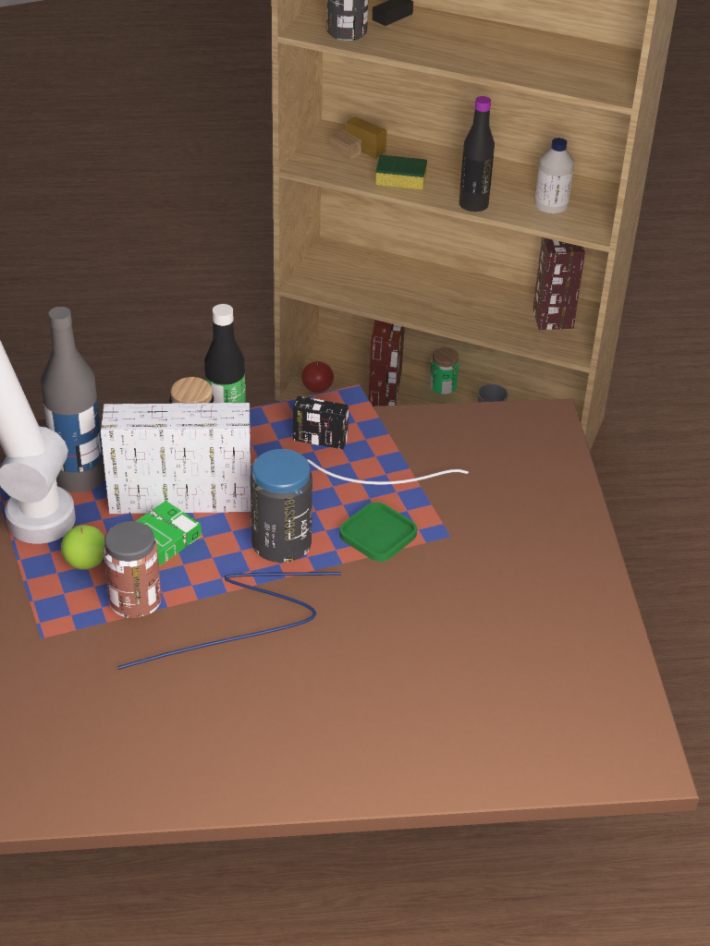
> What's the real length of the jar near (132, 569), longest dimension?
0.4 ft
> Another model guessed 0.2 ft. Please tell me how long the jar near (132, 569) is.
0.4 ft
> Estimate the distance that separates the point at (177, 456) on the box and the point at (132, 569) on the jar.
0.7 ft
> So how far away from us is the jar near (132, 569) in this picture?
6.7 ft
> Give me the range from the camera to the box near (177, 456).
7.2 ft
